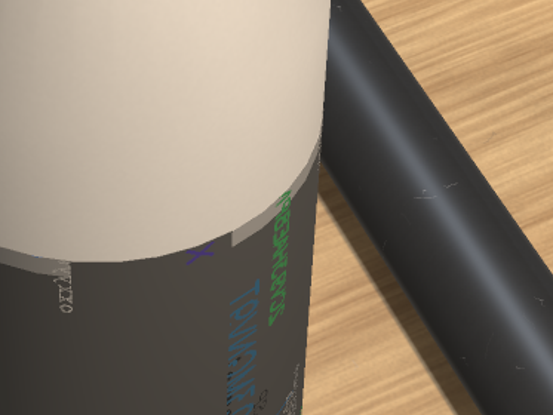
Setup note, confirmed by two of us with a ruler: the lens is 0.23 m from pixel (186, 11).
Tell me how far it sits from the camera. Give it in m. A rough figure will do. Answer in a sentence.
The camera is 0.23 m from pixel (186, 11).
